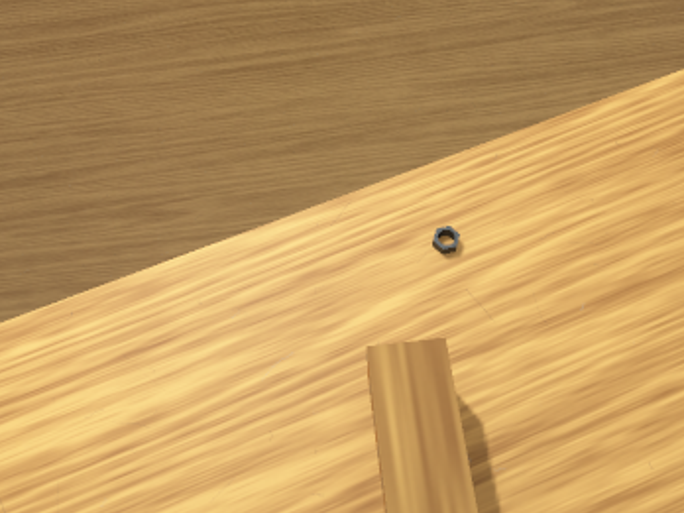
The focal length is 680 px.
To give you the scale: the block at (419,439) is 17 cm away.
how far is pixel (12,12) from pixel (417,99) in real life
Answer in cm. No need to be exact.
85

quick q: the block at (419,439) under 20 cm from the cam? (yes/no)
Yes

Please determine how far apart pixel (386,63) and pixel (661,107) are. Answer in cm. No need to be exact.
105

